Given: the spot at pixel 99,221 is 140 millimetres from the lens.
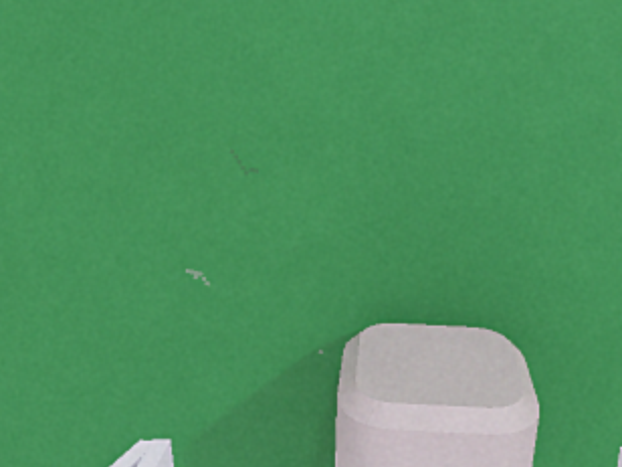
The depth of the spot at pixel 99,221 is 140 millimetres.
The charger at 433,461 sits 113 millimetres from the camera.
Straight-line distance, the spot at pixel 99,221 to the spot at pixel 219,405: 42 millimetres.
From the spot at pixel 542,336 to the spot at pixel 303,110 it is 60 millimetres.
